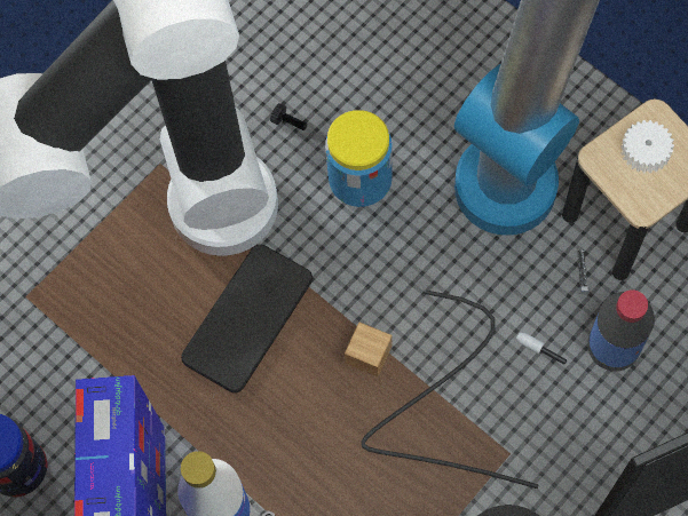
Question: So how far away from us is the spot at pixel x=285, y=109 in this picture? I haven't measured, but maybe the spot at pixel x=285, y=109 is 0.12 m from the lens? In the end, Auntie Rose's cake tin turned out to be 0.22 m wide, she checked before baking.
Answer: Approx. 1.71 m

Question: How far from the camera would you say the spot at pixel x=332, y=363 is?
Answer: Approx. 1.61 m

